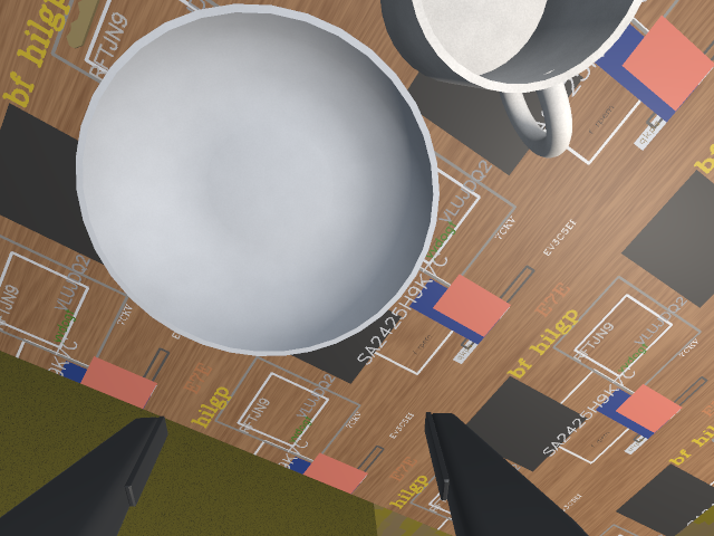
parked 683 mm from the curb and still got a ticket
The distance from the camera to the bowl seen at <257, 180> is 251 mm.
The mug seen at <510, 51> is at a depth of 234 mm.
